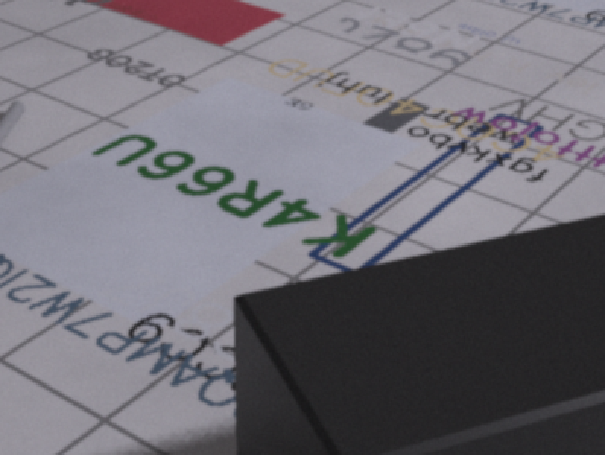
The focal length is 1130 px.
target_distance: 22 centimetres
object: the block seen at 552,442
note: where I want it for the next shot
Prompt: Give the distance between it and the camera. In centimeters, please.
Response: Around 15.3 cm.

